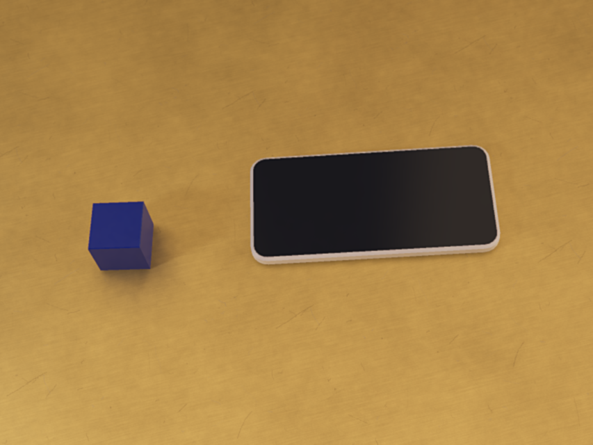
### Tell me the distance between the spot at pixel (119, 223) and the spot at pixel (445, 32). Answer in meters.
0.267 m.

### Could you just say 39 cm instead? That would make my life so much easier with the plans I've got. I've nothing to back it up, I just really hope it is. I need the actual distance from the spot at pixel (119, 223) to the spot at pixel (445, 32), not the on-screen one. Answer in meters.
0.267 m.

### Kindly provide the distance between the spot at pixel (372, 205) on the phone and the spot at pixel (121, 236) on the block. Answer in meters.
0.158 m.

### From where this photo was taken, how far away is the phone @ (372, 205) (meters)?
0.608 m.

